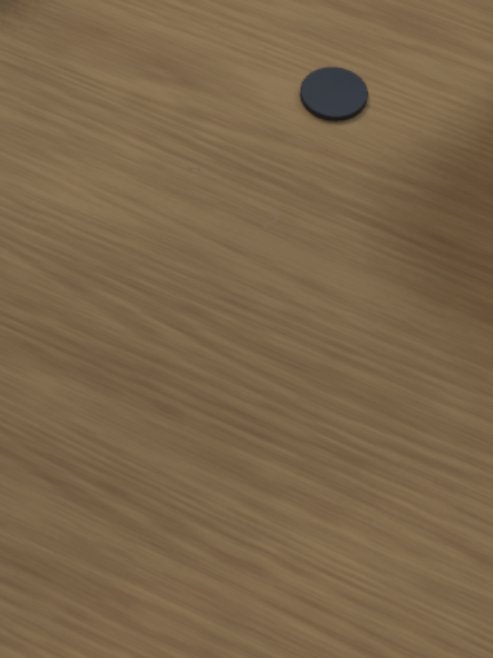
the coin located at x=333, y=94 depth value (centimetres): 50
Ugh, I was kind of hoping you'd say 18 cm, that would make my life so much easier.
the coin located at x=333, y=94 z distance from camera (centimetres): 50
